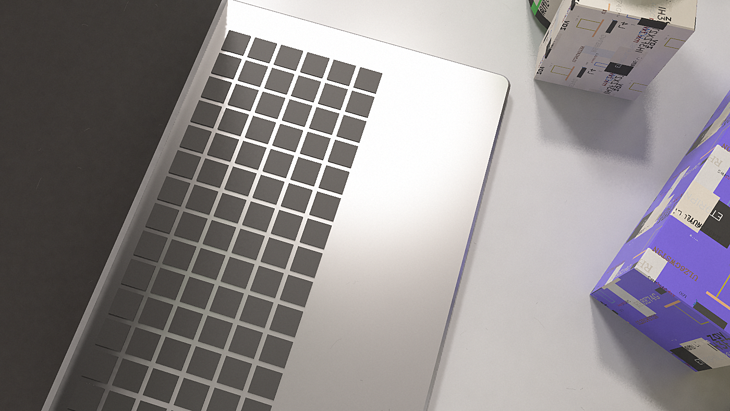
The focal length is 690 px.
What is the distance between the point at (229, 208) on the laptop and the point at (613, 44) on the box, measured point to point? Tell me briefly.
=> approx 262 millimeters
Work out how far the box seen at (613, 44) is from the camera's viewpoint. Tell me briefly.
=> Roughly 429 millimeters from the viewpoint.
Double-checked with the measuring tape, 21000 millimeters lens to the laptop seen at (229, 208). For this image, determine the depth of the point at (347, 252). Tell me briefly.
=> About 428 millimeters from the camera.
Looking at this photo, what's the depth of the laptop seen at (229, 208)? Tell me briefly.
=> Roughly 434 millimeters. The 21000 millimeters figure must have the wrong number or unit.
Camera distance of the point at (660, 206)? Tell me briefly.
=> Close to 422 millimeters.
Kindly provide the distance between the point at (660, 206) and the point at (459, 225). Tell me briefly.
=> ~123 millimeters
